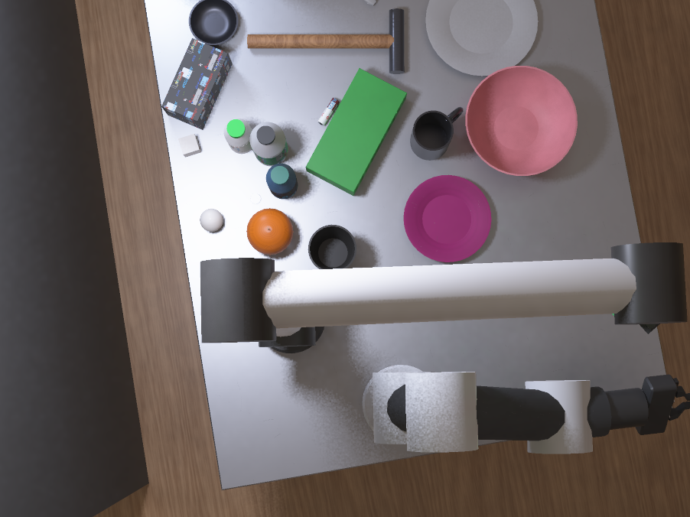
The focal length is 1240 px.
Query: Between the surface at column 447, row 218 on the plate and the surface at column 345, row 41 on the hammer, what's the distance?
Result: 0.35 m
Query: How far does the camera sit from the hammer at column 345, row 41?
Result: 2.15 m
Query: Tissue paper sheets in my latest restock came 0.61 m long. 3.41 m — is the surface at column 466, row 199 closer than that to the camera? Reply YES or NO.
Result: YES
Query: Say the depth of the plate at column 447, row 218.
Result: 2.15 m
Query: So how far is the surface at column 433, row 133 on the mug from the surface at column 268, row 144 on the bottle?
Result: 0.31 m
